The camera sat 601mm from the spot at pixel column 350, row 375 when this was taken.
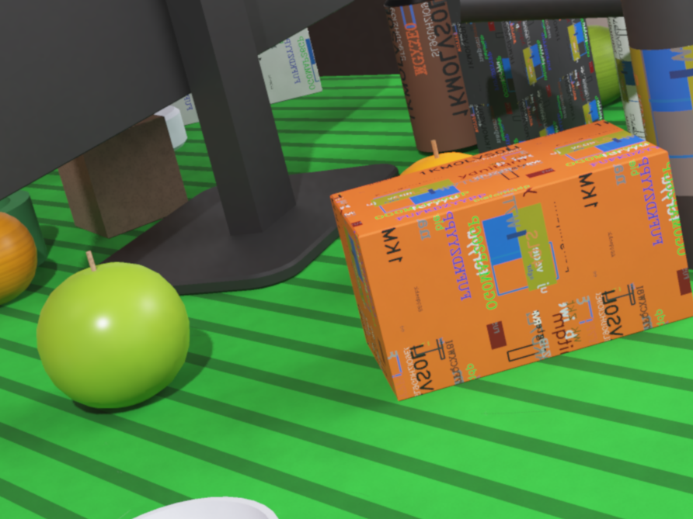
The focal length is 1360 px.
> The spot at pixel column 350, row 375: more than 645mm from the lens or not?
nope
